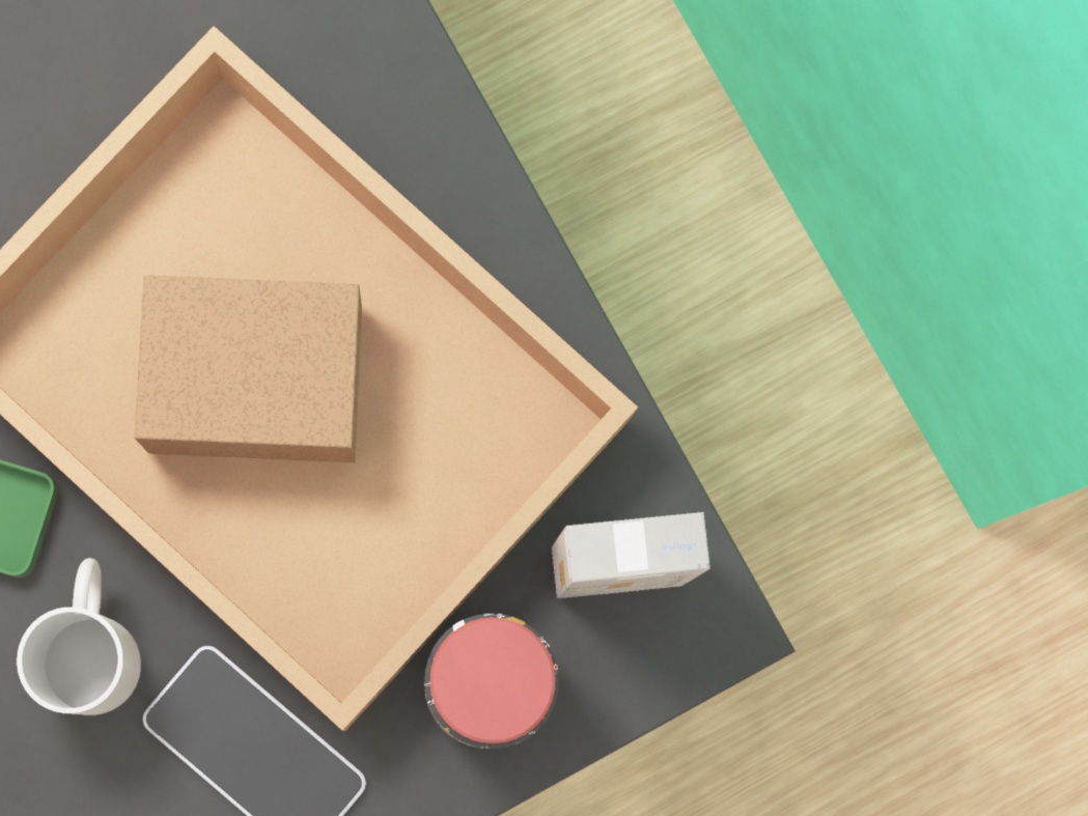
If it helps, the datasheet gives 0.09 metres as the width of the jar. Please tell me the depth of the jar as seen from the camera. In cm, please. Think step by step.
True size ≈ 9.0 cm (your figure)
Edge pixels: (424, 681), (558, 681)
Apparent size = 558 - 424 = 134 px
Focal length ≈ 2440 px
Distance from the camera = focal length · true size / apparent size = 2440 · 9.0 / 134 = 163.9 cm
